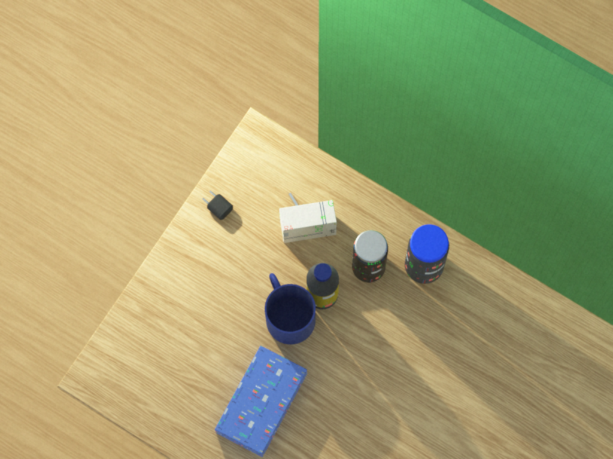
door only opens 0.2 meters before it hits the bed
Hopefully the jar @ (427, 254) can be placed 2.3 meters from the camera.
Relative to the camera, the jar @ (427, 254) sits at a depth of 2.9 meters.
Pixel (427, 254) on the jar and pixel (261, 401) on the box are 0.4 meters apart.
